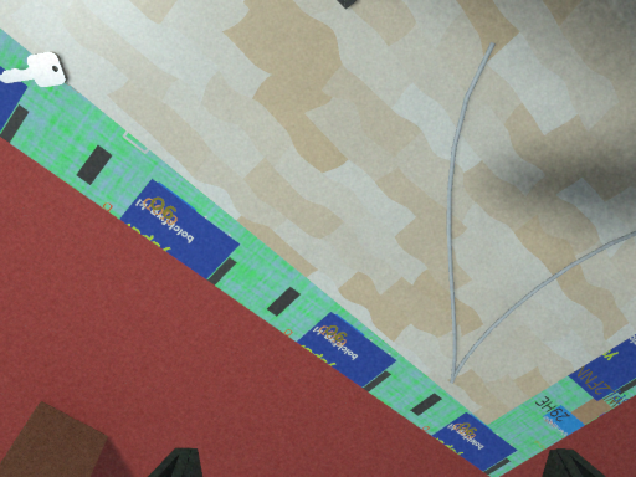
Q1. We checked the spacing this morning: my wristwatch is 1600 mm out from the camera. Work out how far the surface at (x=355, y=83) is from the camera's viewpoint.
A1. 321 mm.

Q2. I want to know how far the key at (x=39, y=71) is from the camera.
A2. 313 mm.

